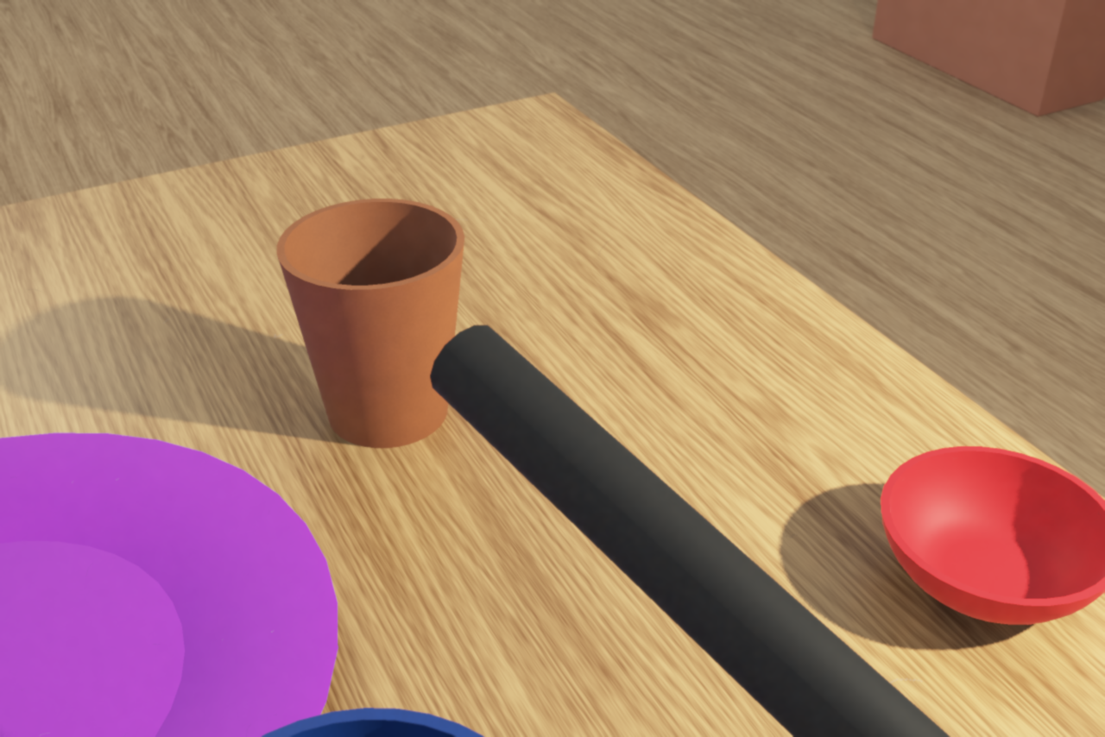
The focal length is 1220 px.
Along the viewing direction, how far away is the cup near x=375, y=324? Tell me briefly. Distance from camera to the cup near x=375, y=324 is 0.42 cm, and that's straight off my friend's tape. I think there's been a mix-up: it looks like 45.4 cm, not 0.42 cm.
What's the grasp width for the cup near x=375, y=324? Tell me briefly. Roughly 6.3 cm.
